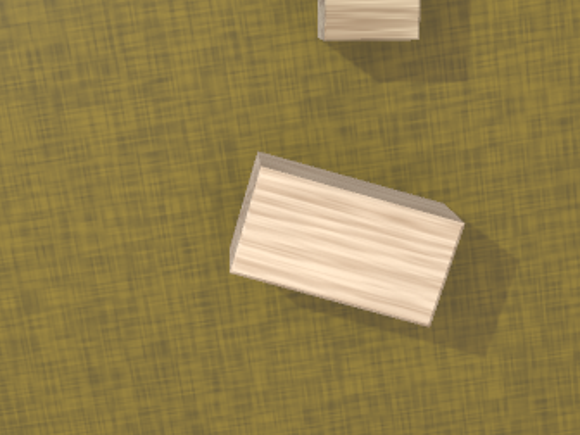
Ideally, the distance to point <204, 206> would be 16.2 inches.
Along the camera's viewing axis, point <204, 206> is 17.3 inches out.
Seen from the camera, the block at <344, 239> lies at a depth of 15.8 inches.
